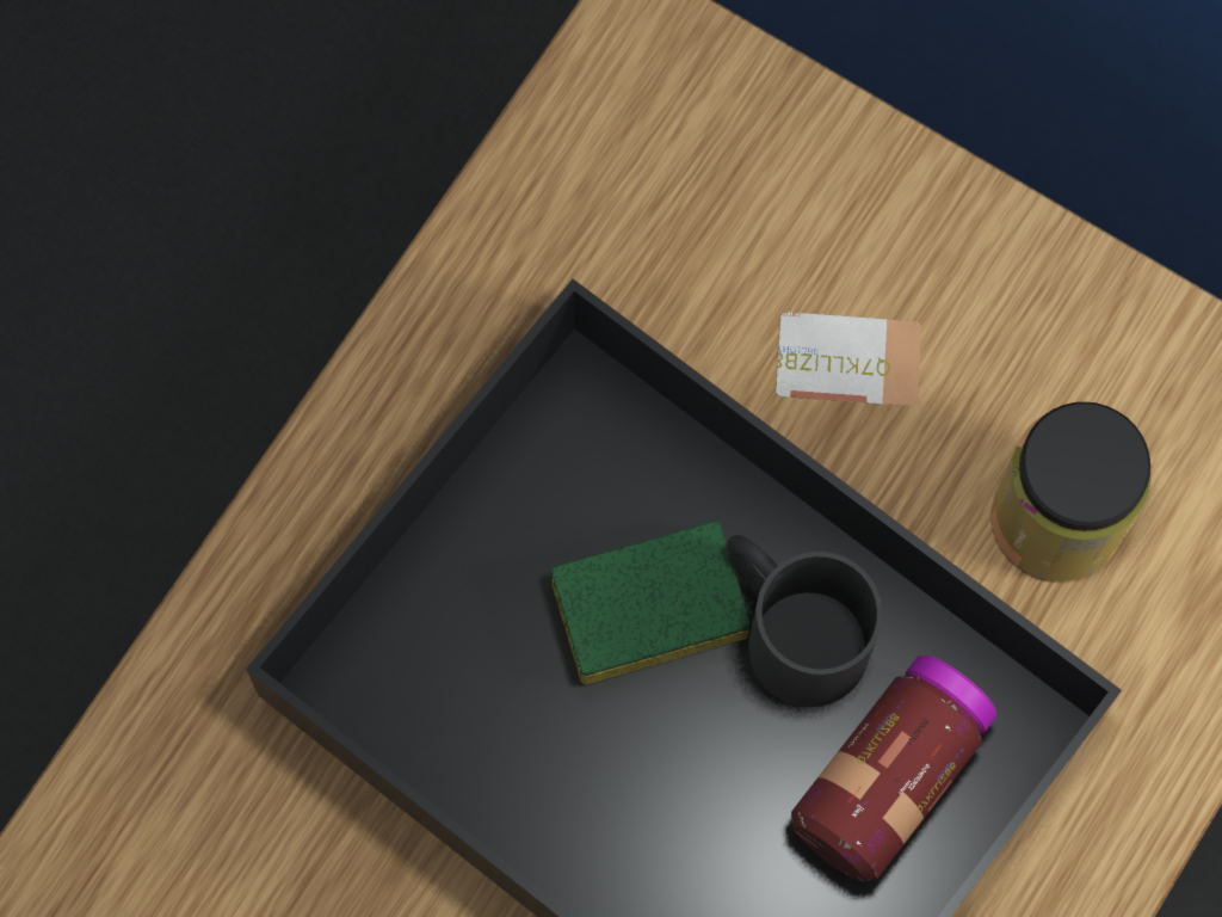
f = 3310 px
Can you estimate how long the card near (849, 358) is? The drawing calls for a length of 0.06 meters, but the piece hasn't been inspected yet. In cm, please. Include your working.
Distance ≈ 202.0 cm
Edges: (778, 353), (918, 364)
Size in the image = √((918 - 778)² + (364 - 353)²) = 140 px
True size = distance · size in the image / focal length = 202.0 · 140 / 3310 = 8.5 cm
